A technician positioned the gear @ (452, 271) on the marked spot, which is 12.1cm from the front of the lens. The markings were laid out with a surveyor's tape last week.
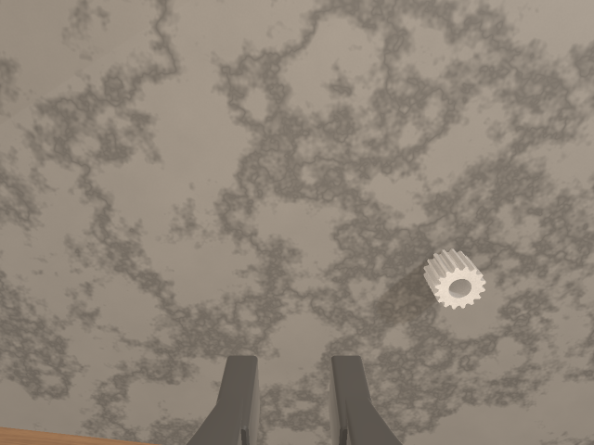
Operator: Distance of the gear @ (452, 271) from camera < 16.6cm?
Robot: yep
